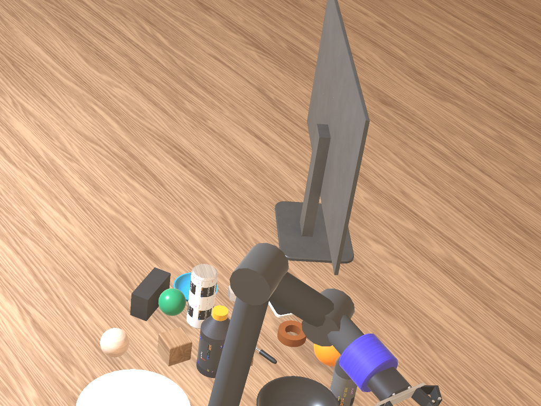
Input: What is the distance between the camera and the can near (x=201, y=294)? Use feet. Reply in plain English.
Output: It's about 7.1 ft away.
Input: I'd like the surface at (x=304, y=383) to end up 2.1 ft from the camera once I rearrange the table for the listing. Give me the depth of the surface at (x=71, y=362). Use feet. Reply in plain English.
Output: Roughly 6.9 ft from the viewpoint.
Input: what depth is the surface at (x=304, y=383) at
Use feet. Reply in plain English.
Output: About 6.8 ft from the camera.
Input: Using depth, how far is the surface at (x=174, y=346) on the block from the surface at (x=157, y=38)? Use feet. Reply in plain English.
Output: Roughly 4.5 ft in a straight line.
